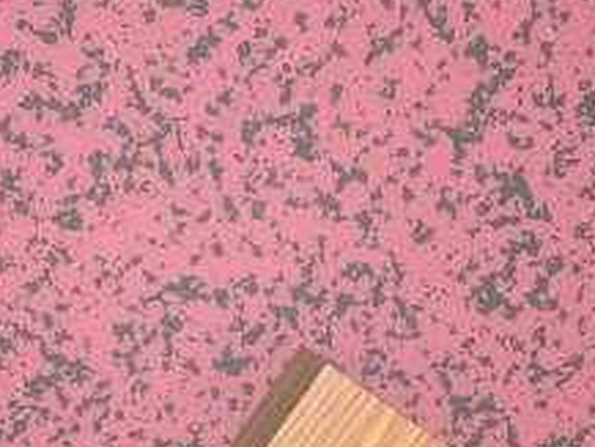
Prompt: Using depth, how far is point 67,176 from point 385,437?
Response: 15 centimetres.

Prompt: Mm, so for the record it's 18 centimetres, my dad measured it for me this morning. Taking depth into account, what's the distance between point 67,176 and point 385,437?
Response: 18 centimetres.

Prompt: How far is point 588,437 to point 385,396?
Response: 10 centimetres.

